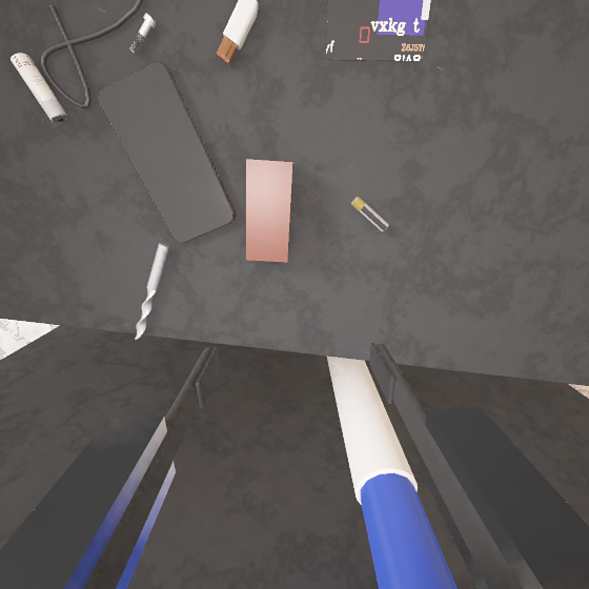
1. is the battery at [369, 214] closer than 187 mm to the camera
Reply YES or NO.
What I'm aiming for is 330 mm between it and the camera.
NO.
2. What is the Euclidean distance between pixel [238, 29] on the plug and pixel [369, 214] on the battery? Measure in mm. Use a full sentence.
A string stretched from pixel [238, 29] on the plug to pixel [369, 214] on the battery would measure 192 mm.
